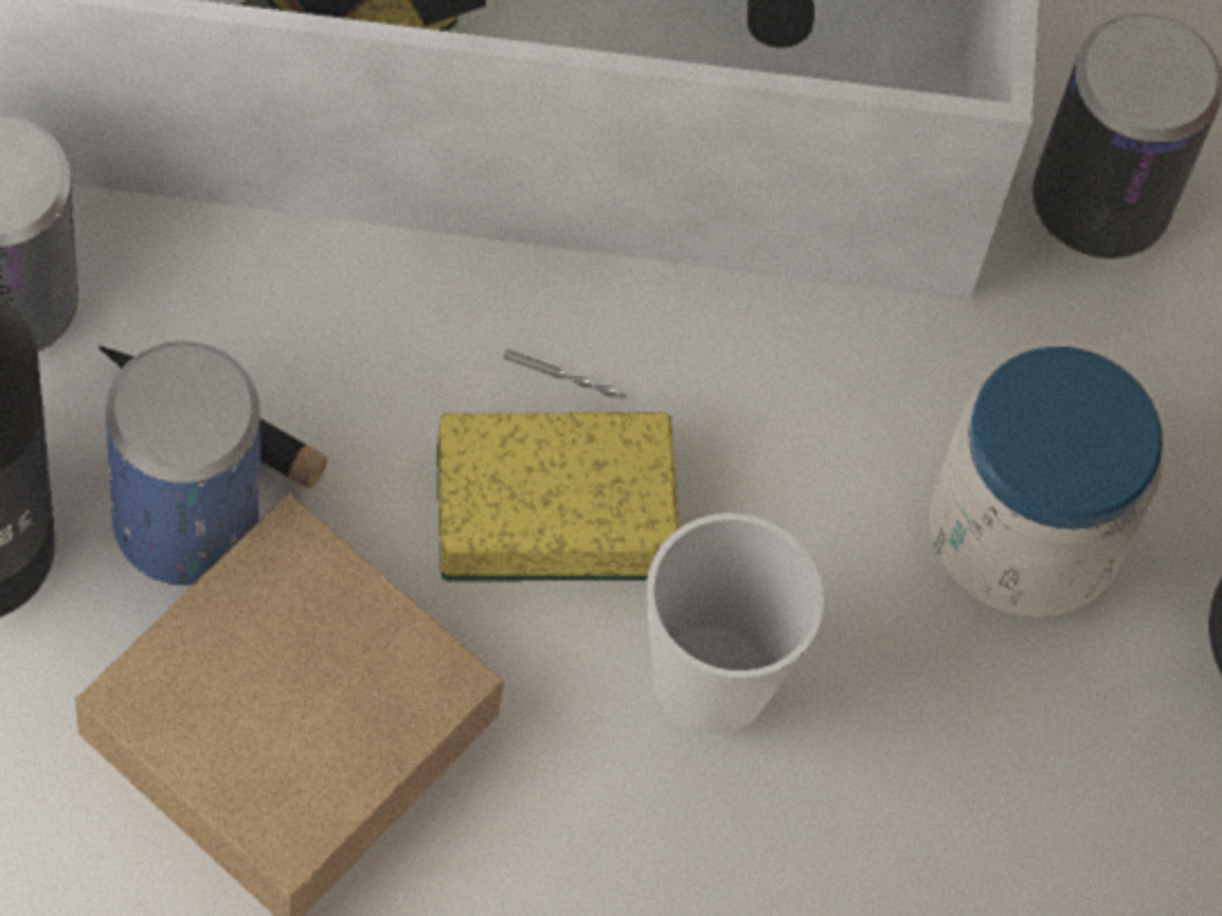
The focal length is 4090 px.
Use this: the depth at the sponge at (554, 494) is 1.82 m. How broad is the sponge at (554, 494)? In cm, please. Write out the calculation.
Depth = 182.0 cm (from the question)
Edges: (558, 412), (558, 579)
Size in the image = 579 − 412 = 167 px
True size = depth × size in the image ÷ focal length = 182.0 × 167 ÷ 4090 = 7.4 cm
